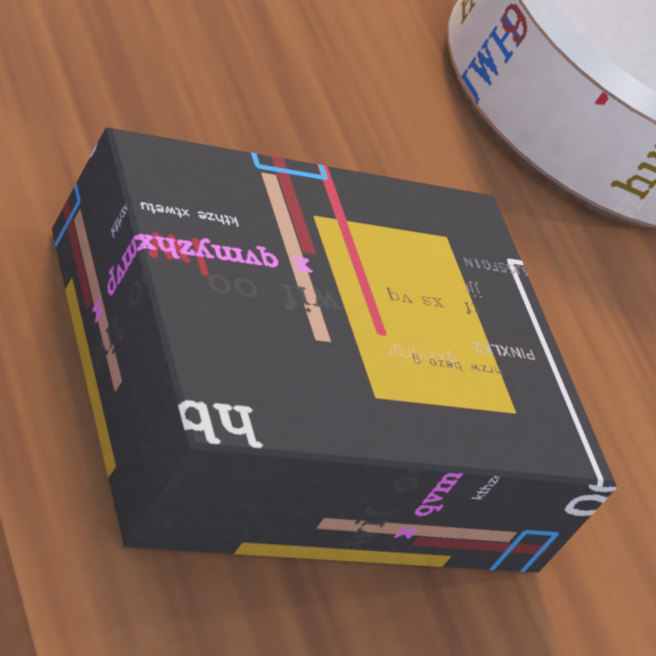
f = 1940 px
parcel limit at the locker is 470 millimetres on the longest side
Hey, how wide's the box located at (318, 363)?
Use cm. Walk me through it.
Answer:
Distance ≈ 34.9 cm
Edge pixels: (75, 334), (565, 365)
Size in the image = sqrt((565 - 75)^2 + (365 - 334)^2) = 491 px
Actual size = distance * size in the image / focal length = 34.9 * 491 / 1940 = 8.8 cm
